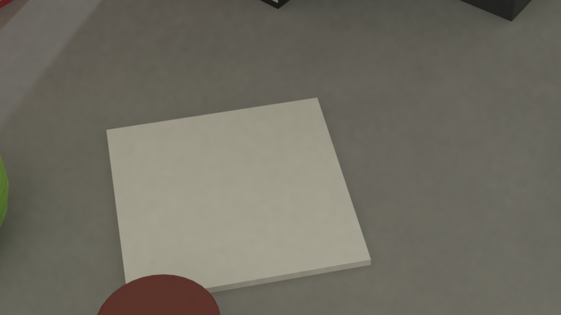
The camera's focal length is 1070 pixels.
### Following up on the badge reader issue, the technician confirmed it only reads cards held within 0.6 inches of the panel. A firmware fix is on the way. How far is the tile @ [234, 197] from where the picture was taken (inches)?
Maybe 19.5 inches.

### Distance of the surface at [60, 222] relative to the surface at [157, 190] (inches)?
Close to 1.8 inches.

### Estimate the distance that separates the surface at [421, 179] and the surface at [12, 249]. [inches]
Just about 7.5 inches.

